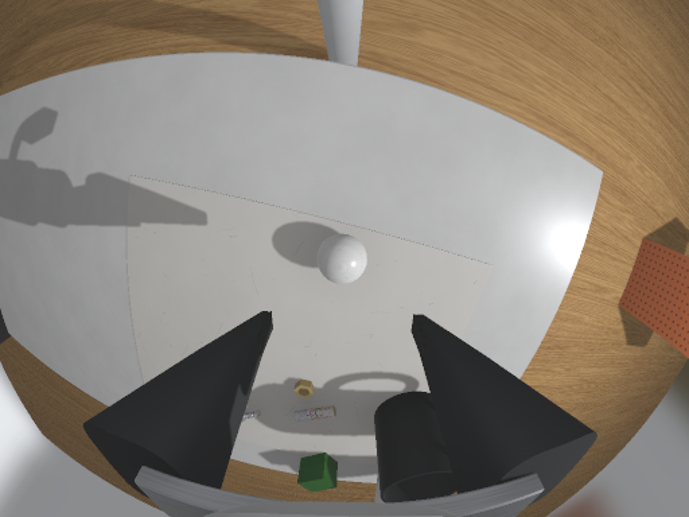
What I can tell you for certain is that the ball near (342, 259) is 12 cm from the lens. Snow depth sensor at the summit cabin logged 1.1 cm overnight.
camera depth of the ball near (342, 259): 12 cm.
